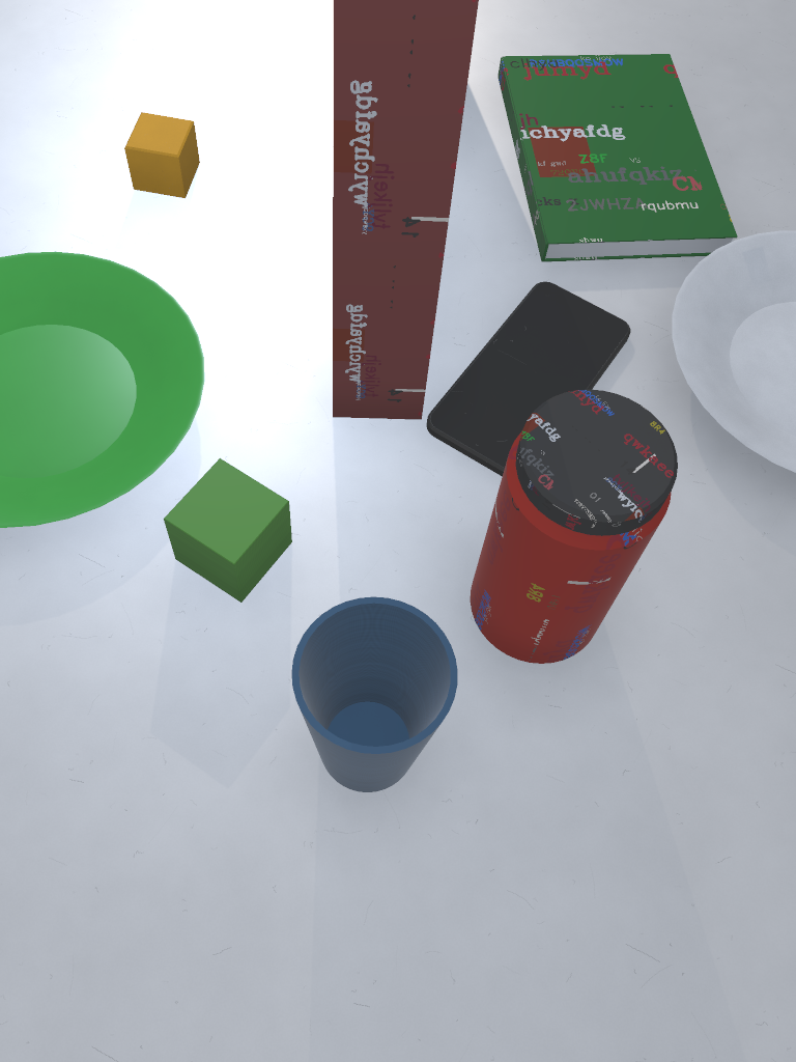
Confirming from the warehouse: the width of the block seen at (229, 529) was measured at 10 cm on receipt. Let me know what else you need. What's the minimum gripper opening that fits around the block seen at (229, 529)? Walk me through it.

Real size ≈ 10.0 cm (from the question)
No estimate is needed, so the answer is 10.0 cm.
